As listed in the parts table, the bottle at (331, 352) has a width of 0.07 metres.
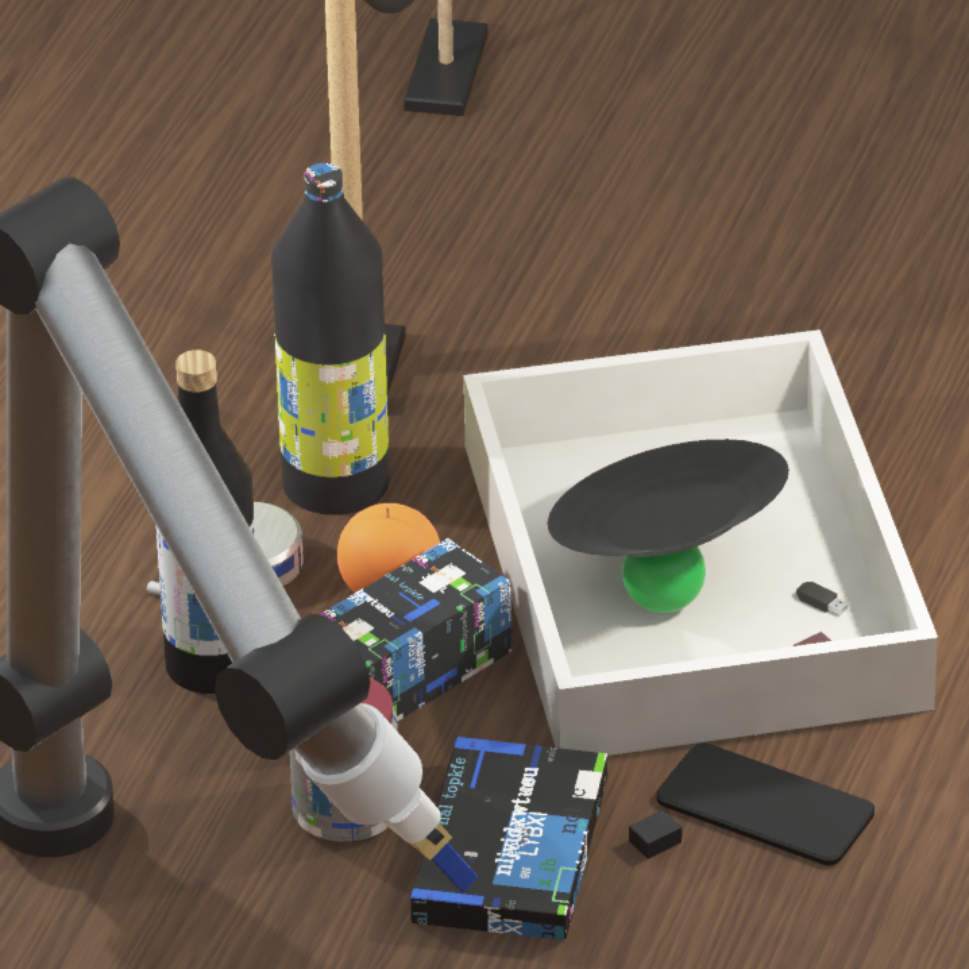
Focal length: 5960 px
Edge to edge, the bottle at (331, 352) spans 0.07 metres.
